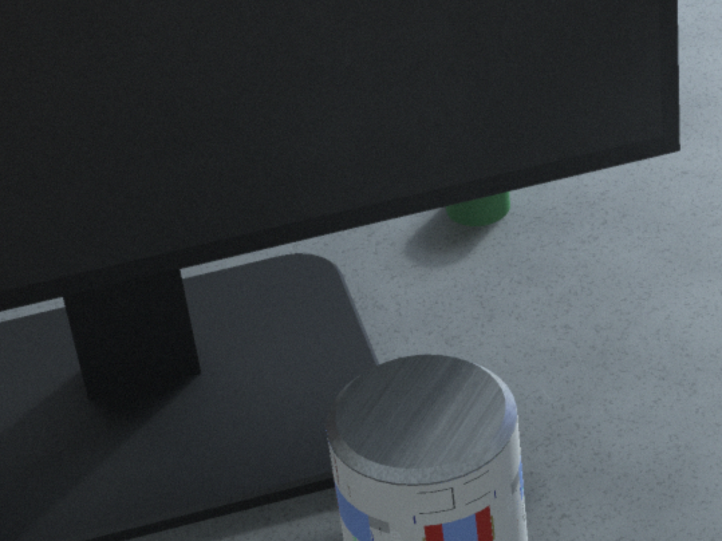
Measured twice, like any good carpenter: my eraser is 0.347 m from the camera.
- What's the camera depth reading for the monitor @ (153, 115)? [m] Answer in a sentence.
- I'd estimate 0.87 meters.
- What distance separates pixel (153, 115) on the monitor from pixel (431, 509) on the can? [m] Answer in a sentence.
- It's about 0.222 meters.
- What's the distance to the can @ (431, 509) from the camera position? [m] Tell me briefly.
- Around 0.763 meters.
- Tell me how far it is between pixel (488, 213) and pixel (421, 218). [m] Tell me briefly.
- About 0.037 meters, straight-line.
